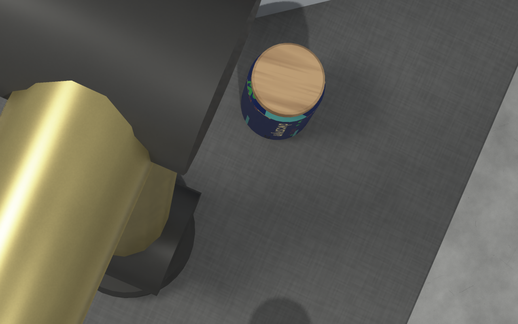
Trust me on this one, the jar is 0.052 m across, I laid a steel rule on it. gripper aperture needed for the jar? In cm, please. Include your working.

True size ≈ 5.2 cm, as given
Answer: 5.2 cm
